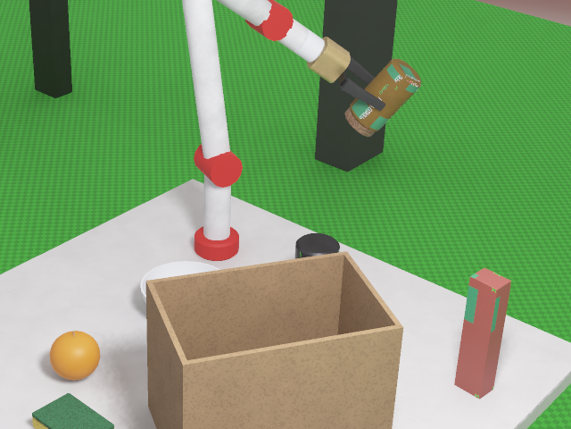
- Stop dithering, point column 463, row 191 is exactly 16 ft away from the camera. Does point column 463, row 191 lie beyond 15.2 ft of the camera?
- Yep
